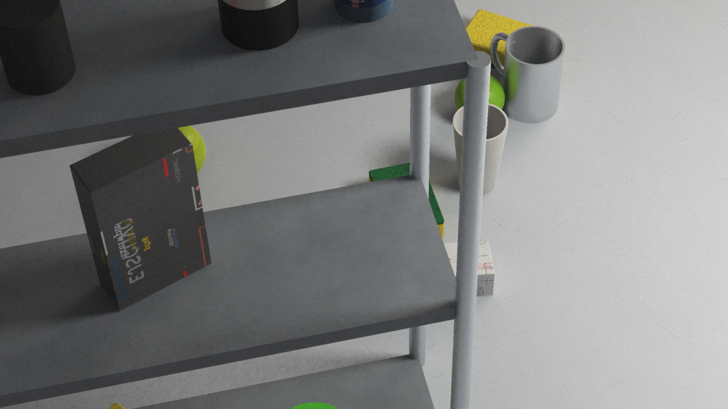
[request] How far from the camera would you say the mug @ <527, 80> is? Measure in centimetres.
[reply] 182.9
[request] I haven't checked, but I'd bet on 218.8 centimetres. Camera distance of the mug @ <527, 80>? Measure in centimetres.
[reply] 182.9
